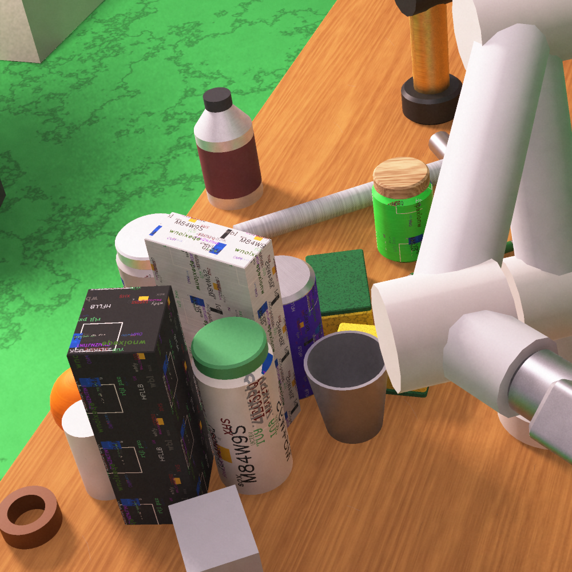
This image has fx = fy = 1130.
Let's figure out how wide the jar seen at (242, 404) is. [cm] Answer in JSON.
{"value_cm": 6.2}
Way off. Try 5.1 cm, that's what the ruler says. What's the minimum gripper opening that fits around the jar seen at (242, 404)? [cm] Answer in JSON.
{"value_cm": 5.1}
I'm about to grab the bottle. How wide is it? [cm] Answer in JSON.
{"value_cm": 5.2}
